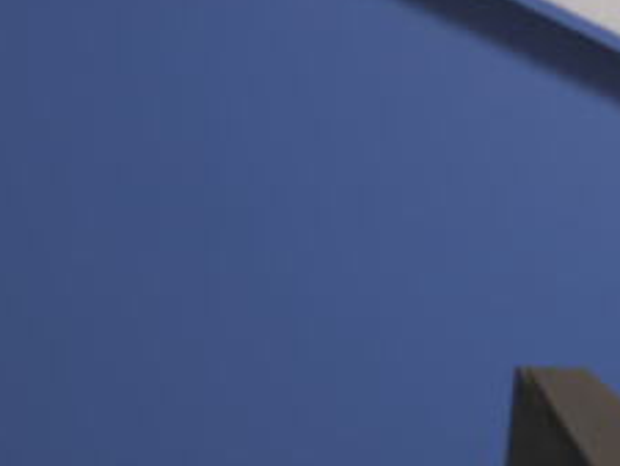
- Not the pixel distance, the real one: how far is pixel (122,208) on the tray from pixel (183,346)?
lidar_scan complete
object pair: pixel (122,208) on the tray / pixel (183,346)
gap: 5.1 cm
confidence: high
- Straight line: 5.1 cm.
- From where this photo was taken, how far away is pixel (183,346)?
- It's 35.6 cm away.
